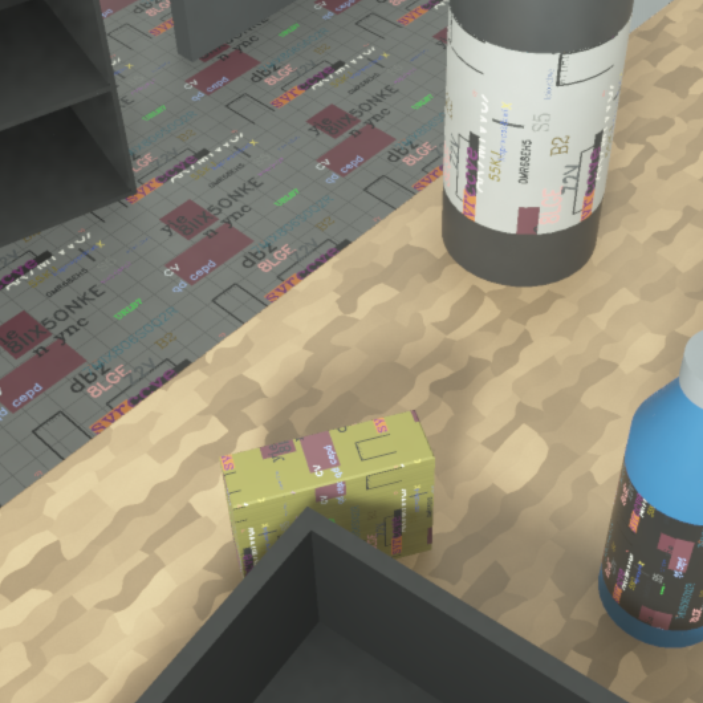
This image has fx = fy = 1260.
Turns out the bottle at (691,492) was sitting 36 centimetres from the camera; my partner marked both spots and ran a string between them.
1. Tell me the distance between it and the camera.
Using the given value, 36 centimetres.
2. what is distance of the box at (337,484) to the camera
That's 40.4 centimetres.
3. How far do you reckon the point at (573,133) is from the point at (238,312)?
89.7 centimetres
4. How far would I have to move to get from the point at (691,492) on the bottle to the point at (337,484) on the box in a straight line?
10.9 centimetres
